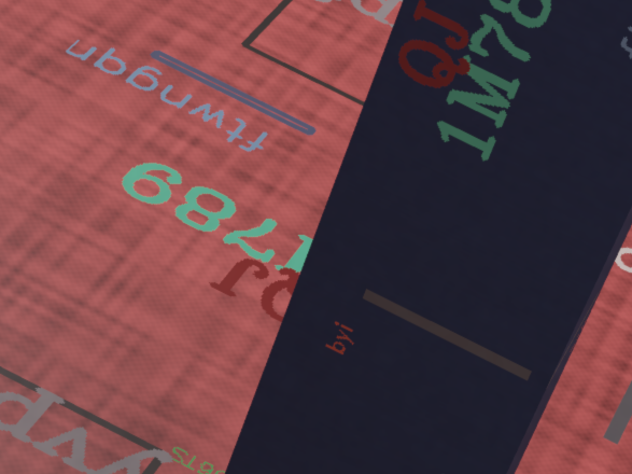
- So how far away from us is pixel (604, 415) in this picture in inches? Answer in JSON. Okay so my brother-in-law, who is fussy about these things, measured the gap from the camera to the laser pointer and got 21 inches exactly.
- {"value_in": 22.5}
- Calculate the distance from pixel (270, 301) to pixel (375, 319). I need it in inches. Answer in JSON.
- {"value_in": 6.8}
